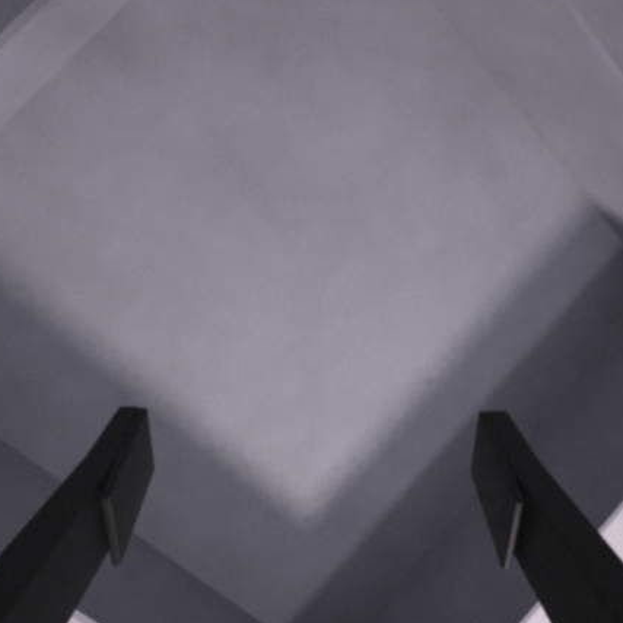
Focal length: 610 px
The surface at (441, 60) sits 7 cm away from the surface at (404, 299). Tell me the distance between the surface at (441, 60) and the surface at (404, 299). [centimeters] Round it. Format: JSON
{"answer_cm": 7}
